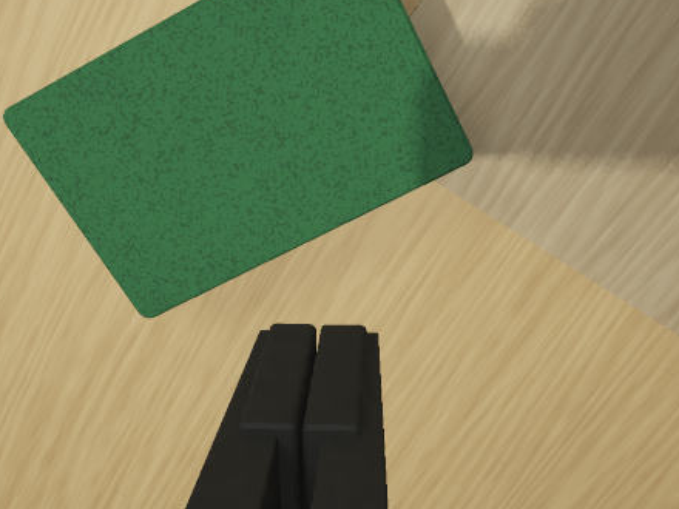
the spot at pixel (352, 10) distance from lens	175 millimeters
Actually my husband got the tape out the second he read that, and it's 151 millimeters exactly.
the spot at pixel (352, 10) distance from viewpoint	151 millimeters
